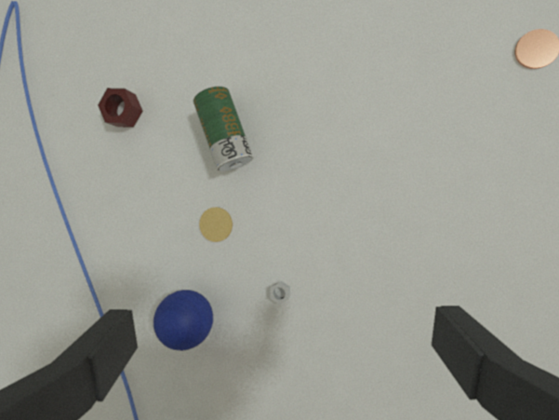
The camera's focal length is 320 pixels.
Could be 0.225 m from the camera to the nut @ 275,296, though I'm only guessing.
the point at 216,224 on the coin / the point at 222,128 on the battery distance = 0.069 m
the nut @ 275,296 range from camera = 0.217 m
